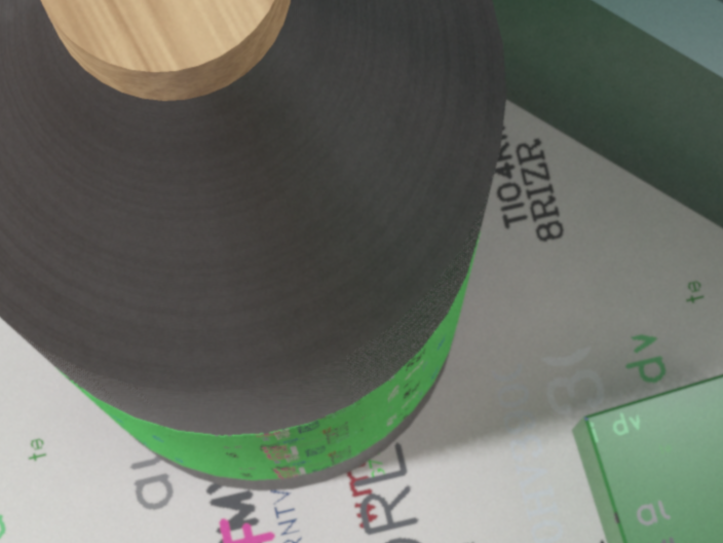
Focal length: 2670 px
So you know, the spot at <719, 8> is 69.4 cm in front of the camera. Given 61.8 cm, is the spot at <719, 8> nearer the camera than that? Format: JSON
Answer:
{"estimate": false}
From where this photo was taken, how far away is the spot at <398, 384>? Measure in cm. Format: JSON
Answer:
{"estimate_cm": 66.4}
